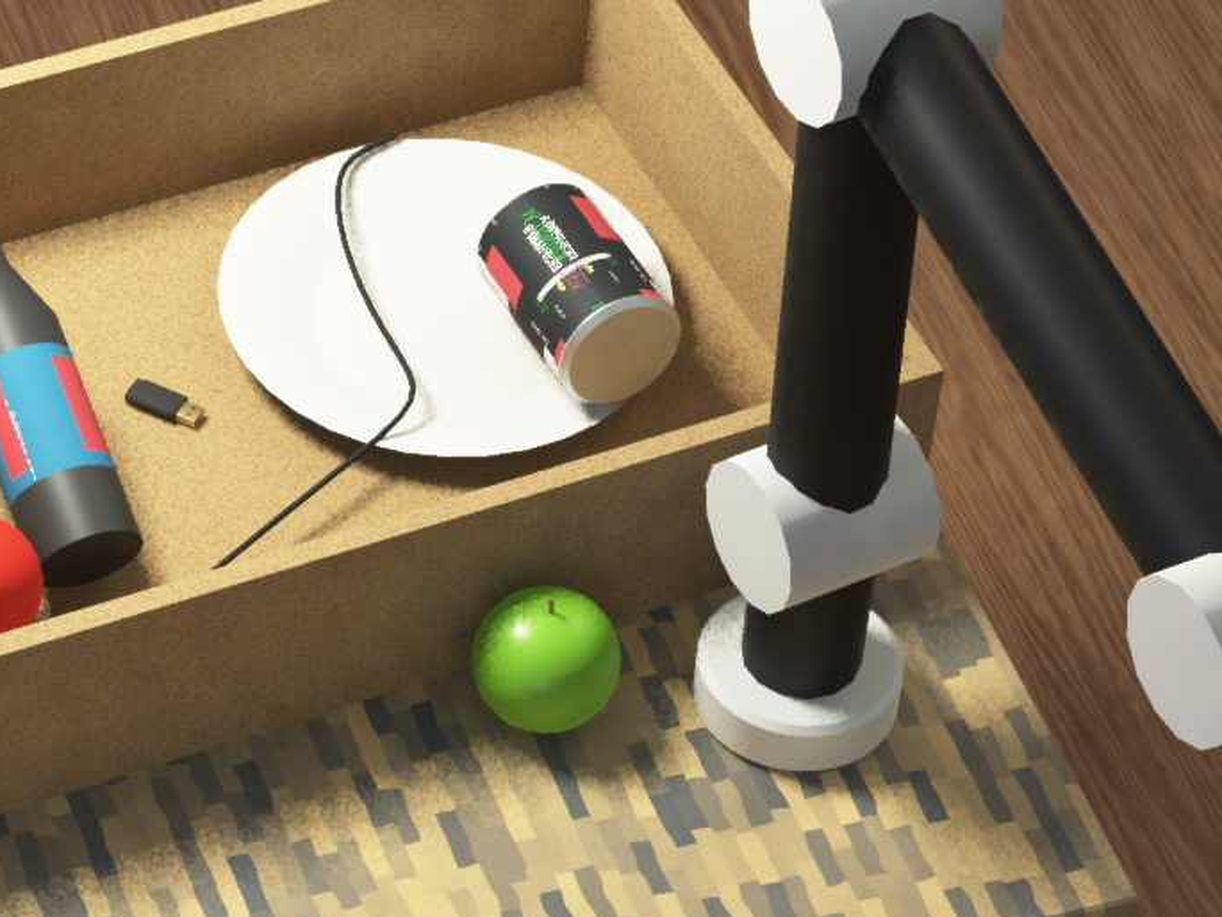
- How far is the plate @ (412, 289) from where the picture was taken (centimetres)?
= 333
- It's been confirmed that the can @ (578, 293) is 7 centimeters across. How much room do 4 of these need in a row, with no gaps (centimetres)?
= 28
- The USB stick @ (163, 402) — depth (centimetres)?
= 310
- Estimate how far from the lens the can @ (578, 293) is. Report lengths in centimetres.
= 307
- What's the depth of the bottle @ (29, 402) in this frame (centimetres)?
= 299
